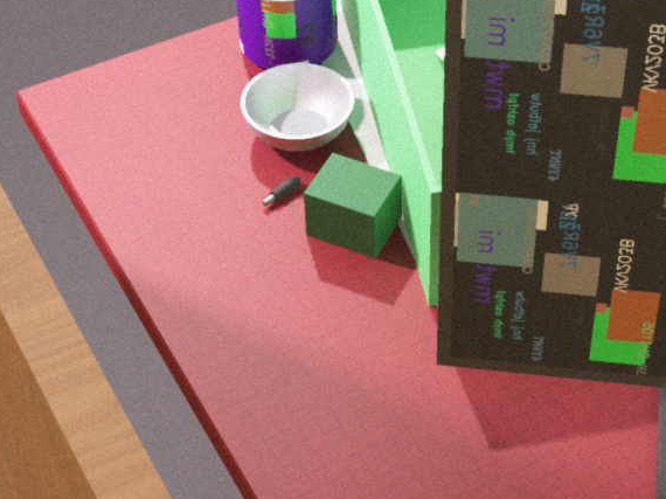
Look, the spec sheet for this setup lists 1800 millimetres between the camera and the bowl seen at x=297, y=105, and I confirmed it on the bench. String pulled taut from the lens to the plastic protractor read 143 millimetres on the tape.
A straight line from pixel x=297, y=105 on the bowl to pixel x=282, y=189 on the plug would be 134 millimetres long.
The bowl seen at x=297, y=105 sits 1800 millimetres from the camera.
